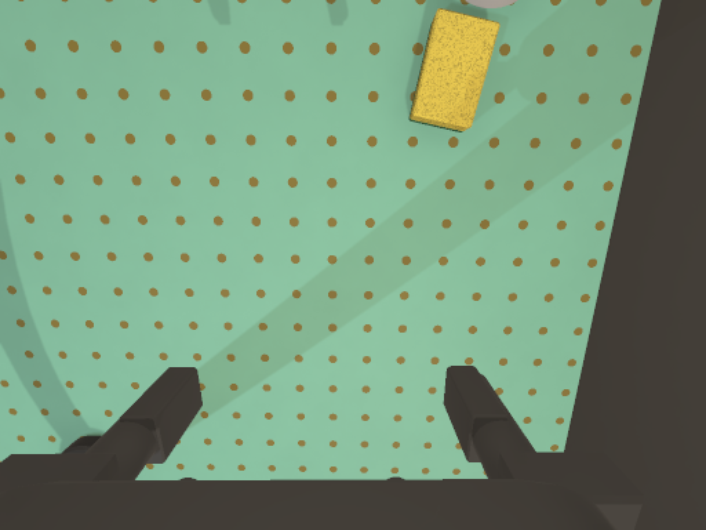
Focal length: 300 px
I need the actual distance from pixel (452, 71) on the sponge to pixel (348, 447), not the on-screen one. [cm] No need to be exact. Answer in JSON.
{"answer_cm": 44}
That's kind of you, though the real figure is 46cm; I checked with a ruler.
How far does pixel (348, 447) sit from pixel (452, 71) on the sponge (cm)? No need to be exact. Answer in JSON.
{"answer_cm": 46}
